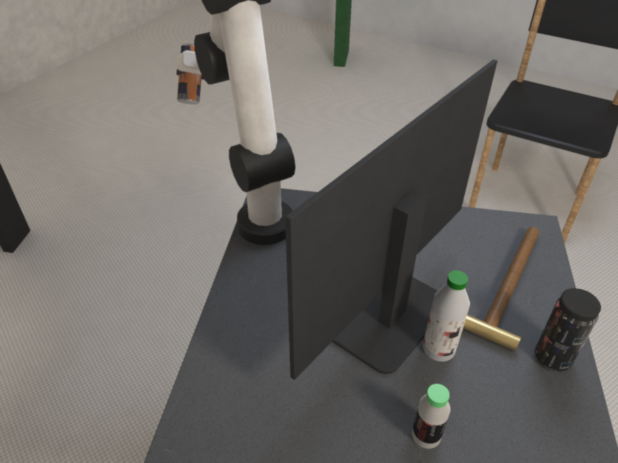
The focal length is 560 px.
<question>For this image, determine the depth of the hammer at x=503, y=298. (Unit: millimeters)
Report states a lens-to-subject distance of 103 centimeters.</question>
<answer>1030 millimeters.</answer>
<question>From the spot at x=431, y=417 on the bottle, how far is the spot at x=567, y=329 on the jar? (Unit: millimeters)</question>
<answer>~268 millimeters.</answer>
